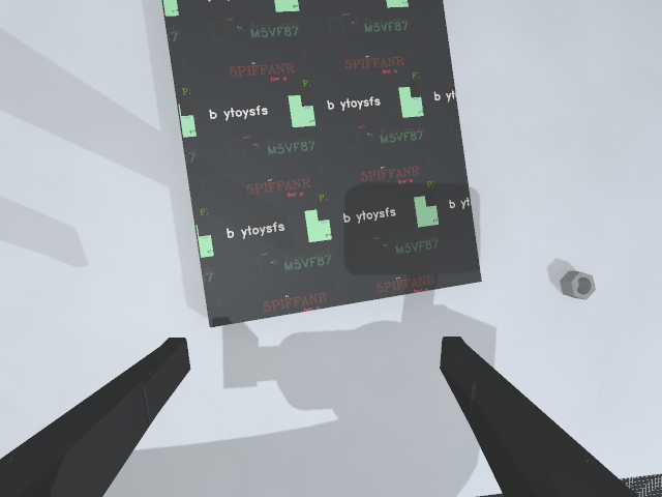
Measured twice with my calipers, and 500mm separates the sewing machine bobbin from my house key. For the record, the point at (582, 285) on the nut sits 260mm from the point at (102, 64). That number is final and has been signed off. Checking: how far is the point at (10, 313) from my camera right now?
132mm
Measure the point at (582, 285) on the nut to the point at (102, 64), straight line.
260mm
